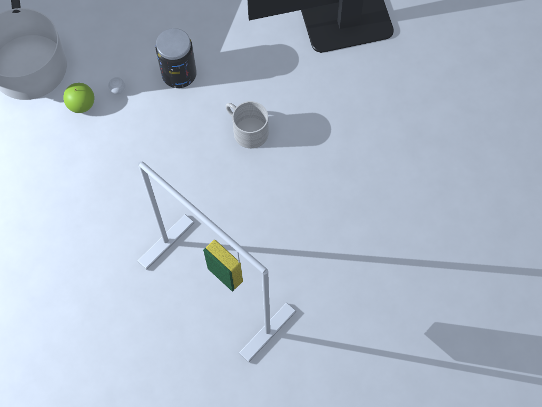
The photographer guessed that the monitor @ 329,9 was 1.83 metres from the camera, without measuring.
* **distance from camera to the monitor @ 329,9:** 2.43 metres
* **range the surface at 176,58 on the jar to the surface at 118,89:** 0.19 metres
